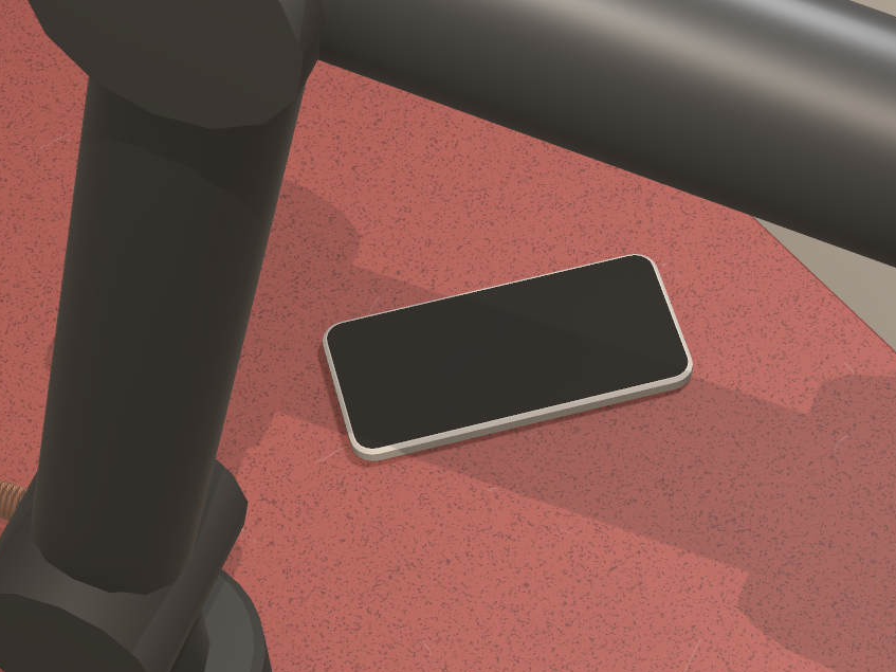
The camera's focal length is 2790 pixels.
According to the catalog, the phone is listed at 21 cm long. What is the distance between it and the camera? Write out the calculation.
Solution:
Actual size ≈ 21.0 cm (as stated)
Endpoints: (337, 396), (674, 315)
Size in pixels = sqrt((674 - 337)^2 + (396 - 315)^2) = 347 px
Depth = focal length * actual size / size in pixels = 2790 * 21.0 / 347 = 168.8 cm
